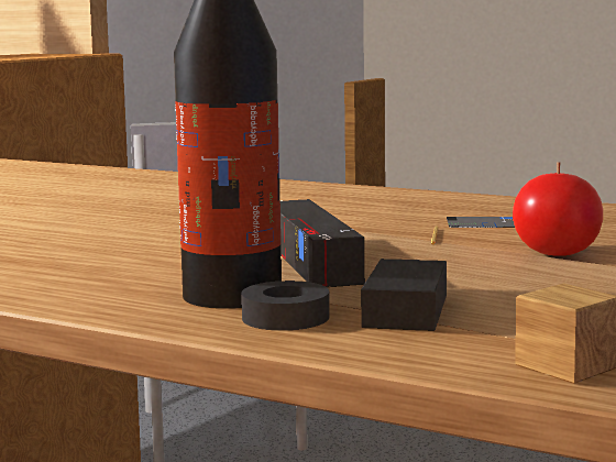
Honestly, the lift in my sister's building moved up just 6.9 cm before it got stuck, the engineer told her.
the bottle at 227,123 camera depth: 75 cm.
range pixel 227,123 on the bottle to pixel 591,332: 29.5 cm.
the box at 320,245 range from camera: 82.2 cm.
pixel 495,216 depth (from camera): 110.4 cm.
